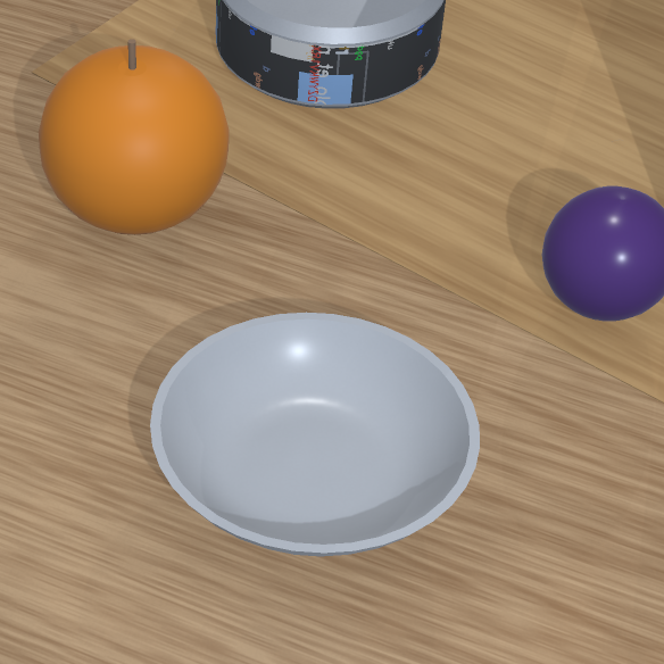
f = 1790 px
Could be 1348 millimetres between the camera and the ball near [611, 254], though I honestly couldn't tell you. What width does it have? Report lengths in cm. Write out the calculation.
Depth: about 55.8 cm
Edges: (562, 302), (660, 205)
Size in pixels = sqrt((660 - 562)^2 + (302 - 205)^2) = 138 px
Actual size = depth * size in pixels / focal length = 55.8 * 138 / 1790 = 4.3 cm
